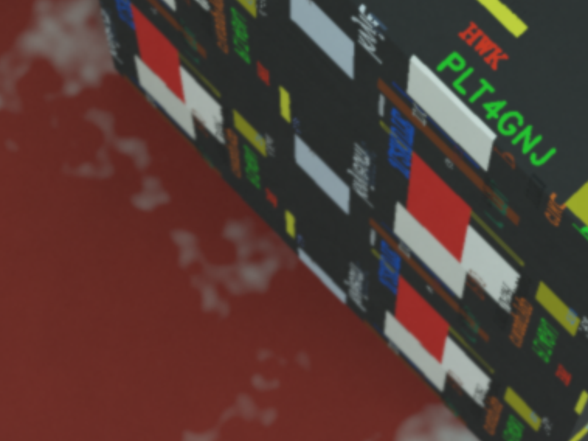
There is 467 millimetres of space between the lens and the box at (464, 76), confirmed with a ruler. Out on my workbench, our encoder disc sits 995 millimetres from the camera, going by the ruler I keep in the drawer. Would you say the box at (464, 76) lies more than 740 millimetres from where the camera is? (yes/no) no
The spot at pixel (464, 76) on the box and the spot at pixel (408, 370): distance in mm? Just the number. 218
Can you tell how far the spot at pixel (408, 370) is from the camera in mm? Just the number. 675
